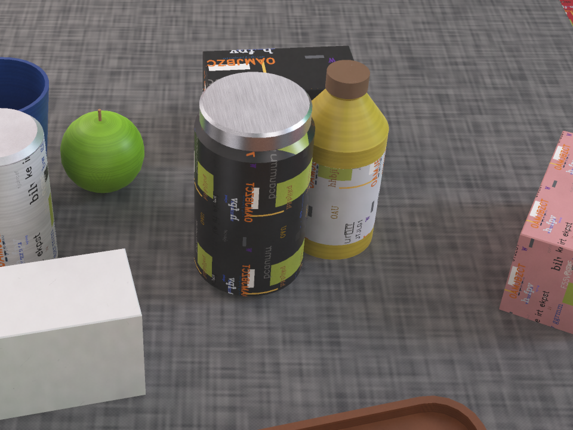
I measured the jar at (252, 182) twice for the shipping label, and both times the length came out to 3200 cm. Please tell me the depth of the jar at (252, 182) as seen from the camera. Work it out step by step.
3200 cm can't be right, so I'll go by the picture.
True span: about 16.2 cm
Opposite edges: (252, 296), (255, 72)
Span in the image = sqrt((255 - 252)^2 + (296 - 72)^2) = 224 px
Focal length: about 1020 px
Depth = focal length * true span / span in the image = 1020 * 16.2 / 224 = 73.8 cm
